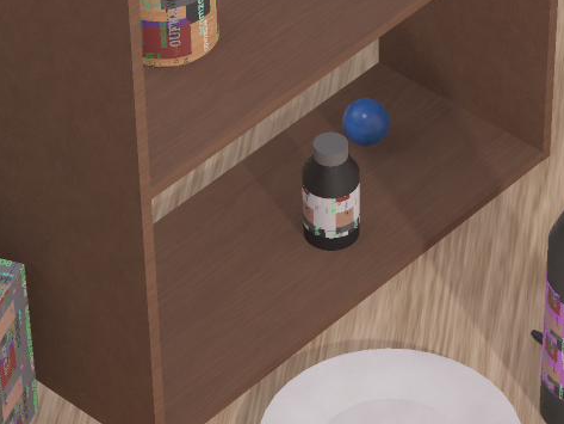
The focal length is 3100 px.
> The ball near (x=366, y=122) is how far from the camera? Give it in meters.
2.78 meters
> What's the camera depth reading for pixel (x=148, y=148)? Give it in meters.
2.39 meters
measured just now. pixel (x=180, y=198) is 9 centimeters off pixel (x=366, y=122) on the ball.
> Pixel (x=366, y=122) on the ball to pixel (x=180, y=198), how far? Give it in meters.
0.09 meters
